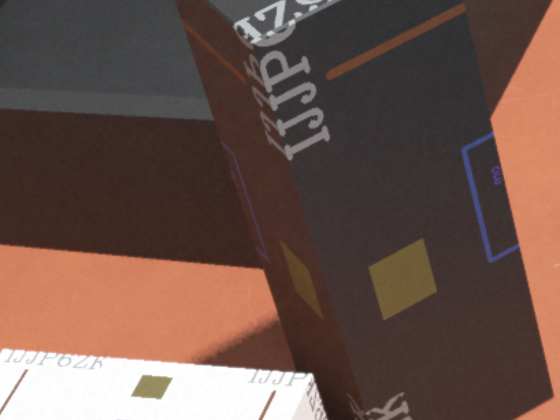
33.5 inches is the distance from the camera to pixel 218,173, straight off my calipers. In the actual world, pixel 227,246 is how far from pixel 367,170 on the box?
8.2 inches.
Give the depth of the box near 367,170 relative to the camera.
26.8 inches.
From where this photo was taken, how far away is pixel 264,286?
34.3 inches.
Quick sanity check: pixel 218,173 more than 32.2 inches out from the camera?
Yes.
